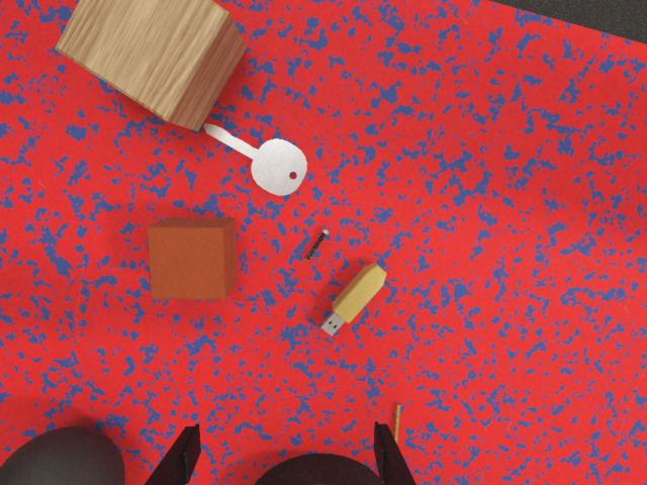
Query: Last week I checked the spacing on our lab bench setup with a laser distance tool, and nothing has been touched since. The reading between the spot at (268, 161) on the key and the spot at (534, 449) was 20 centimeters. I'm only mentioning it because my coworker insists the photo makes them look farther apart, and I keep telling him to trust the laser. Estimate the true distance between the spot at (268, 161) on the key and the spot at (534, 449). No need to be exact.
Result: I get 20 centimeters.
